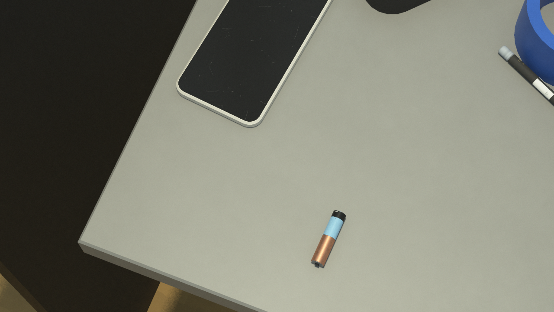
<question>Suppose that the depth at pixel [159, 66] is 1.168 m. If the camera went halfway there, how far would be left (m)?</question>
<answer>0.584</answer>
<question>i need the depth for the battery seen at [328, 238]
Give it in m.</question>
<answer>0.748</answer>
